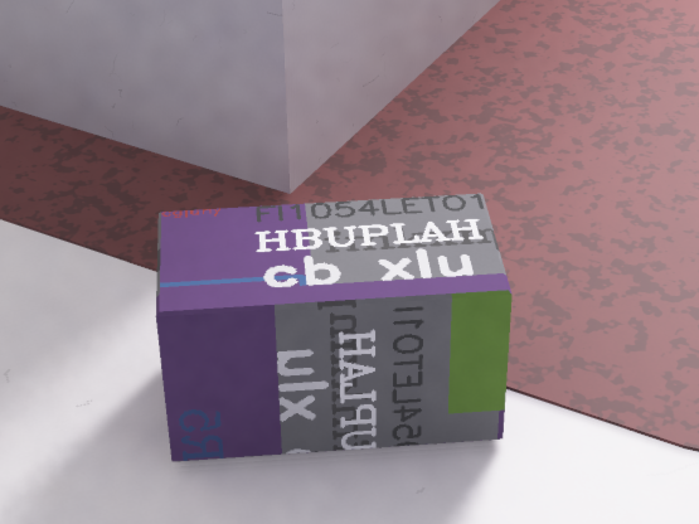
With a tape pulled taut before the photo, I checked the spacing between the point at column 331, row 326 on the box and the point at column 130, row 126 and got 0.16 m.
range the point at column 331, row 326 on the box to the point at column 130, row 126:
0.16 m.
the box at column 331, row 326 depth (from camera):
0.34 m.
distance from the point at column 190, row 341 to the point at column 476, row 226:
0.07 m.
